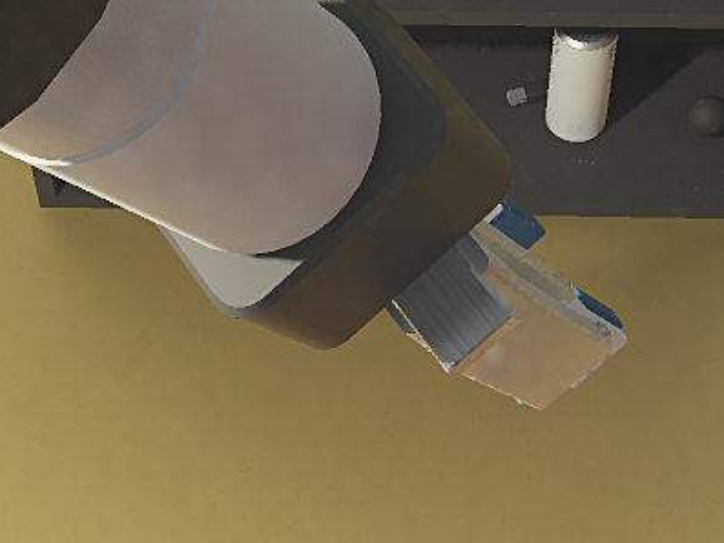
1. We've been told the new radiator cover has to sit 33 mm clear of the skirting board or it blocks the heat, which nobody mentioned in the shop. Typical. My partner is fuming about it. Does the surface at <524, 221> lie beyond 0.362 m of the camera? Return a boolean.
true
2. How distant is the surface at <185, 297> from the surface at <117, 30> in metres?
1.535 m
